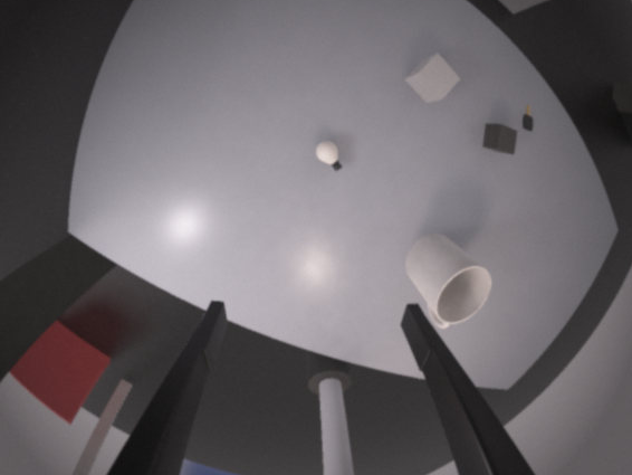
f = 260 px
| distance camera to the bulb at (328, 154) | 11.7 inches |
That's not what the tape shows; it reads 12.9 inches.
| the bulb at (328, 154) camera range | 12.9 inches |
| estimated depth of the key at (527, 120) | 13.1 inches |
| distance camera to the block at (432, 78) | 10.8 inches |
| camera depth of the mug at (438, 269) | 13.1 inches |
